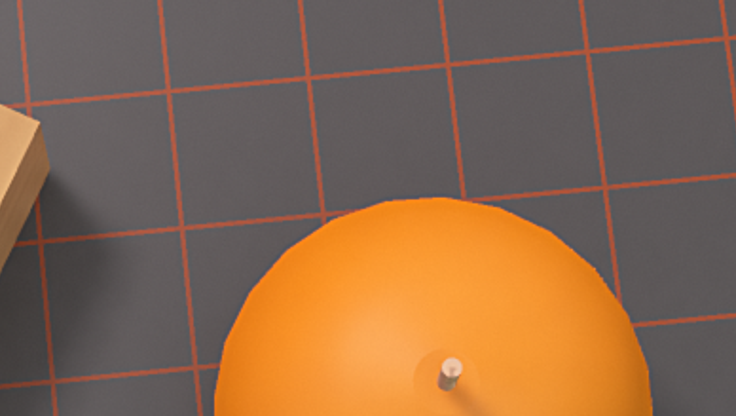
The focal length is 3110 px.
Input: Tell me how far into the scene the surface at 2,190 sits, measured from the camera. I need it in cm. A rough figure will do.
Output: 43
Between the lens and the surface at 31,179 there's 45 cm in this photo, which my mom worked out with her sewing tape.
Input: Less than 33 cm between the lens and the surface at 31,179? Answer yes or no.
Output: no
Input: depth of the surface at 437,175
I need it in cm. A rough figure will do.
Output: 47
